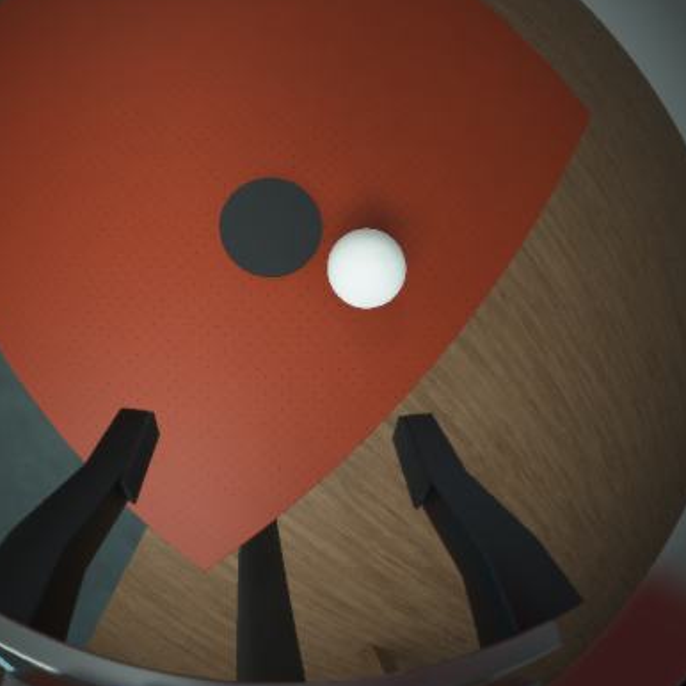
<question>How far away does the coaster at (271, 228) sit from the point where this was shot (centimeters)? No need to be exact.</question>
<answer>approximately 28 cm</answer>
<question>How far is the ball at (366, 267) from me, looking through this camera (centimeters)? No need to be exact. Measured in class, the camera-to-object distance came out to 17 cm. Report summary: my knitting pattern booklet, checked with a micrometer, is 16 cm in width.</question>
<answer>17 cm</answer>
